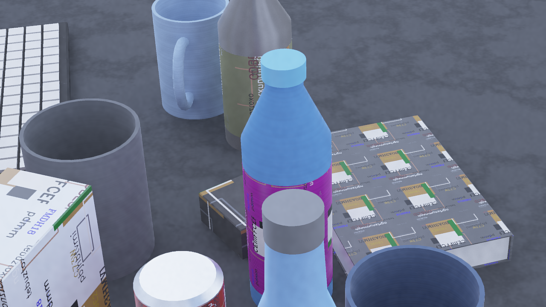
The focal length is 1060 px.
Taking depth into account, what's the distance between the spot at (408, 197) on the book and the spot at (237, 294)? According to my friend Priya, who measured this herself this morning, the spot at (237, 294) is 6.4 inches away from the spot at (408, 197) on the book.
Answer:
6.4 inches
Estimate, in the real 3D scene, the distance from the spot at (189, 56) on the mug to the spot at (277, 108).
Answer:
11.8 inches
